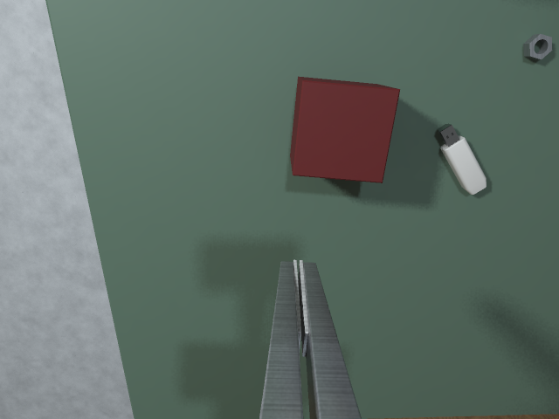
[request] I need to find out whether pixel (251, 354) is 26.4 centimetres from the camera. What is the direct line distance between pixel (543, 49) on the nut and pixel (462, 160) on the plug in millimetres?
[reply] about 79 mm
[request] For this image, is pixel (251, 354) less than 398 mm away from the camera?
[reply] yes
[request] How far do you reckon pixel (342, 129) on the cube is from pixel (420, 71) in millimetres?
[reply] about 79 mm
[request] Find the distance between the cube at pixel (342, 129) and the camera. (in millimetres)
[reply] about 209 mm
